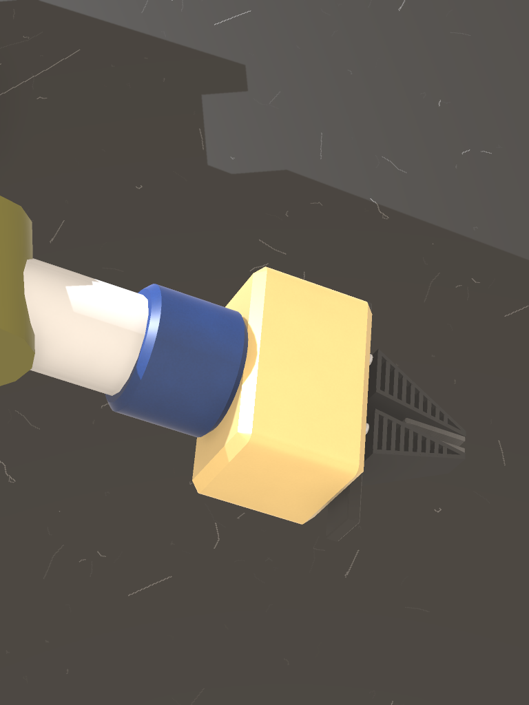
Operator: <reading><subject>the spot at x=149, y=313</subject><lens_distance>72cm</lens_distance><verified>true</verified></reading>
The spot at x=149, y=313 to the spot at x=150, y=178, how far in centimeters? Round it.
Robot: 35cm
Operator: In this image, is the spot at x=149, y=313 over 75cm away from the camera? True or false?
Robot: False
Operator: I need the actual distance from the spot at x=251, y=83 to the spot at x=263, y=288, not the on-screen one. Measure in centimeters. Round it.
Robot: 37cm
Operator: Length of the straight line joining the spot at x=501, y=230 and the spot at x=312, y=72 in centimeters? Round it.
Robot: It comes to 15cm.
